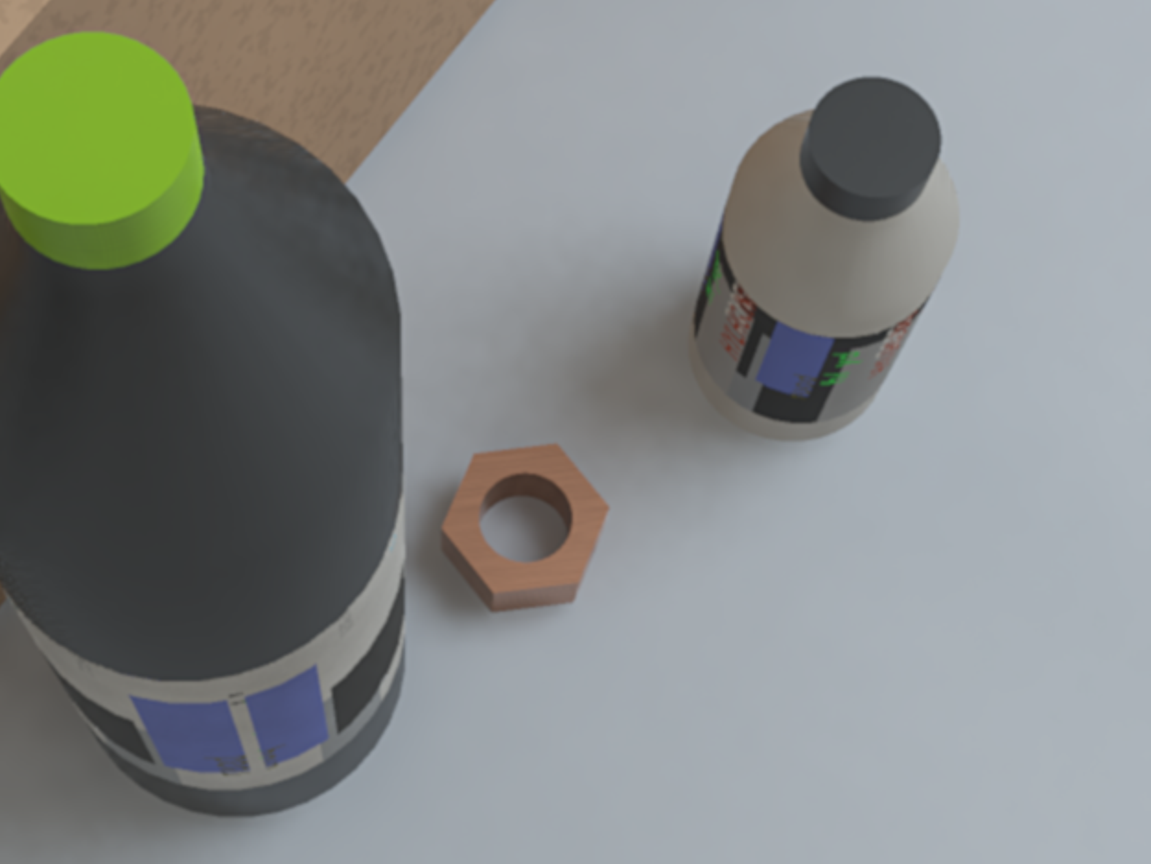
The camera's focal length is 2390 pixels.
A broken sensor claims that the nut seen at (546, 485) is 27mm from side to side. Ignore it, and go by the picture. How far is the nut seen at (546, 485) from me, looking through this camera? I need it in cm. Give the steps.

Real span: about 3.9 cm
Edge pixels: (453, 499), (591, 556)
Span in the image = sqrt((591 - 453)^2 + (556 - 499)^2) = 149 px
Distance from the camera = focal length * real span / span in the image = 2390 * 3.9 / 149 = 62.6 cm
